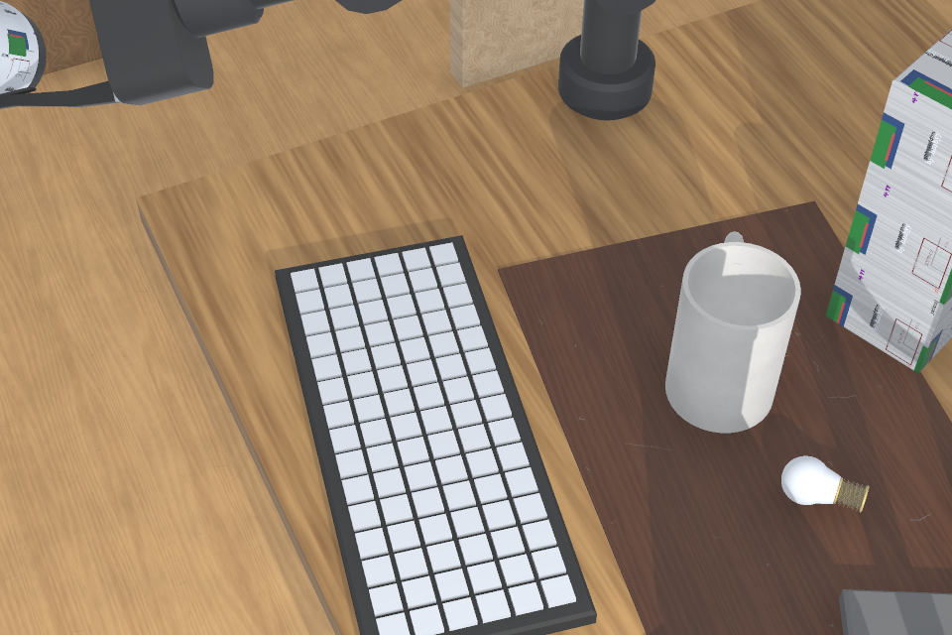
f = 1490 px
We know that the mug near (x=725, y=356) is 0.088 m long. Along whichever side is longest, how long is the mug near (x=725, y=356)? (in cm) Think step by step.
Actual size: about 8.8 cm, as given
So the length is 8.8 cm.
